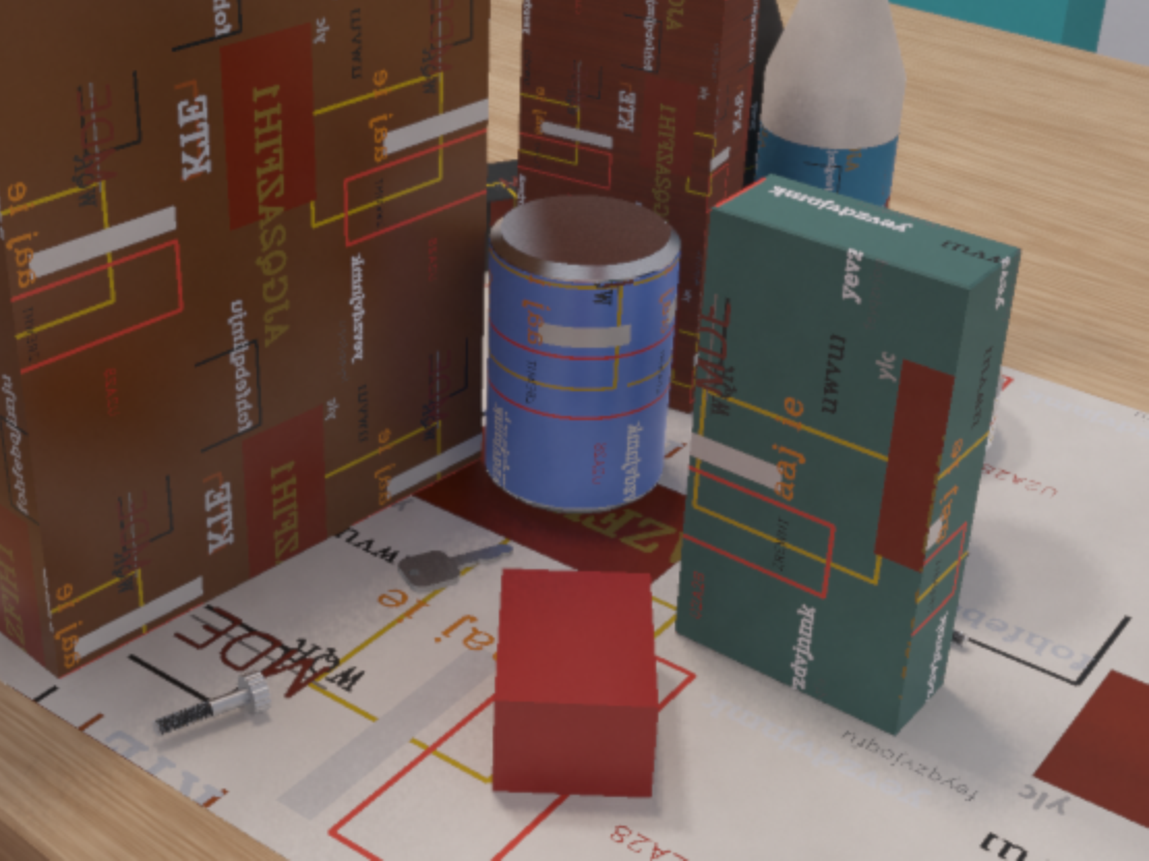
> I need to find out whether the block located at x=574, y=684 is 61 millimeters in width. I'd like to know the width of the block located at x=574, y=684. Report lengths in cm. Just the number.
5.1
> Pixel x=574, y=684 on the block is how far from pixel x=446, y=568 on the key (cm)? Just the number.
12.3
